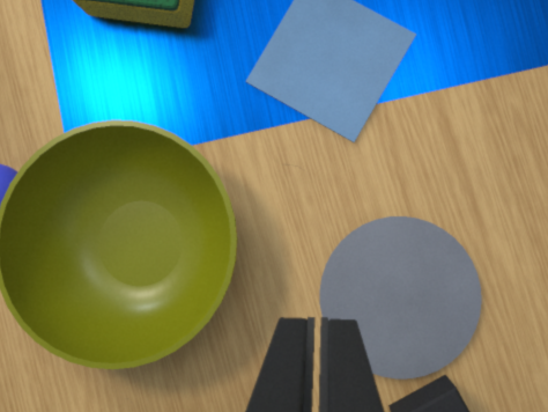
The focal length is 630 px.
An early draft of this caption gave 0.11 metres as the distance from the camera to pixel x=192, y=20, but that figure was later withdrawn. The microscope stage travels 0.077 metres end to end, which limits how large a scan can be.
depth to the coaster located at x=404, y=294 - 0.35 metres
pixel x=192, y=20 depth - 0.38 metres
